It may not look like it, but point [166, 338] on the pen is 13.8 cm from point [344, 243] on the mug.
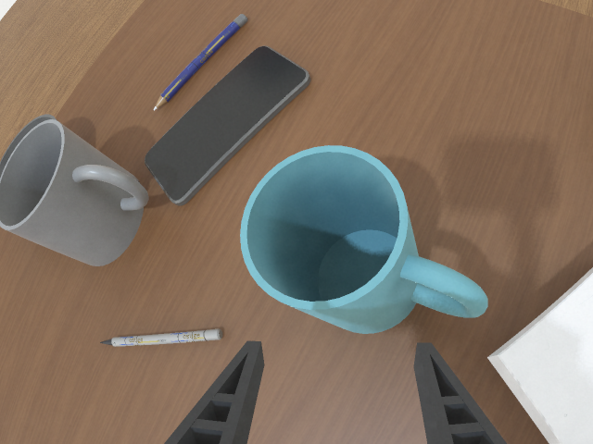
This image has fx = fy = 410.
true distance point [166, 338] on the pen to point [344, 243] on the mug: 13.8 cm
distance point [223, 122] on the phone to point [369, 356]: 20.6 cm
